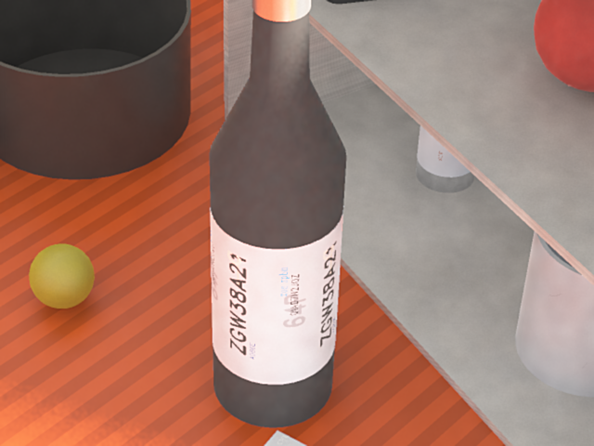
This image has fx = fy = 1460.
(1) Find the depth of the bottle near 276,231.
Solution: About 31.2 in.
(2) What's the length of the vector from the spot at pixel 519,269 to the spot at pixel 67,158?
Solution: About 13.2 in.
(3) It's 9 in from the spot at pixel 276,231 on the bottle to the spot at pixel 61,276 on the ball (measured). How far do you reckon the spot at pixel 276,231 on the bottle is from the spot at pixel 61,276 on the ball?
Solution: 9 in.
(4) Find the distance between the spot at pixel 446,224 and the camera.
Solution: About 44.5 in.
